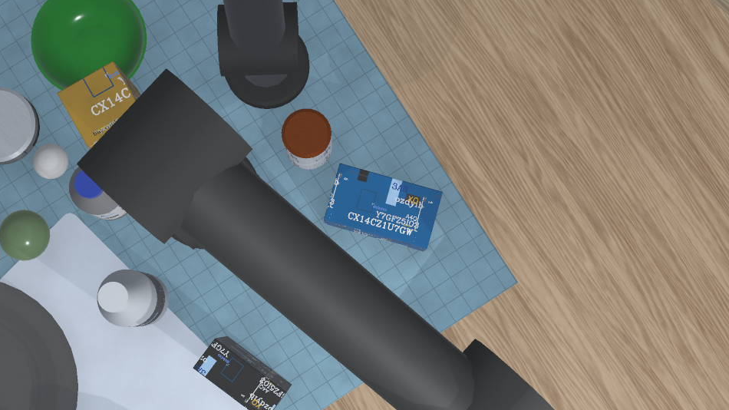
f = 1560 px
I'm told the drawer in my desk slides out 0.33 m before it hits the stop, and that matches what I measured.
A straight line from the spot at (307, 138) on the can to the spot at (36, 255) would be 0.34 m long.
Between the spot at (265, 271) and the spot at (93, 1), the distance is 0.65 m.
